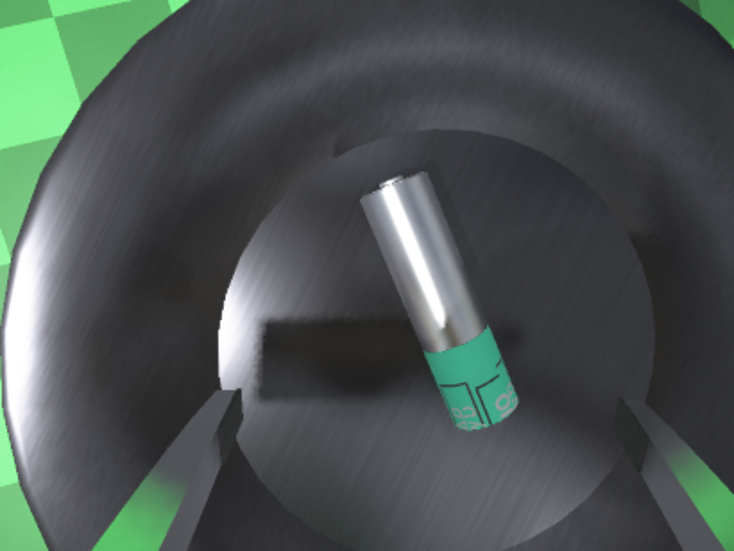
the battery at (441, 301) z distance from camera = 13.7 cm
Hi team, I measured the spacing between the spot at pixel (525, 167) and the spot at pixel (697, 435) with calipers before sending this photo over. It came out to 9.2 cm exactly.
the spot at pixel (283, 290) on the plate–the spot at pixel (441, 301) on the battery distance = 4.4 cm
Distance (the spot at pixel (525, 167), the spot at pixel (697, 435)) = 9.2 cm
